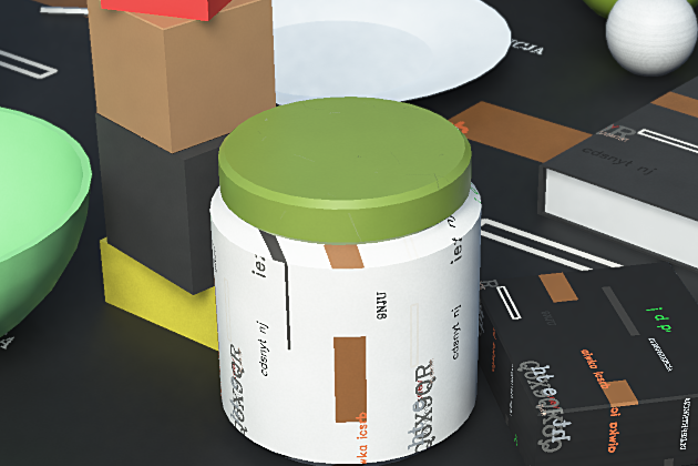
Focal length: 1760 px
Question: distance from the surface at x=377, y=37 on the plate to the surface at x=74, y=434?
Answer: About 351 mm apart.

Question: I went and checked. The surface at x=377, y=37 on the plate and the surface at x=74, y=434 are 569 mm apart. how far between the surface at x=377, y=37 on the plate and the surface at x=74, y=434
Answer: I'll go with the given 569 mm.

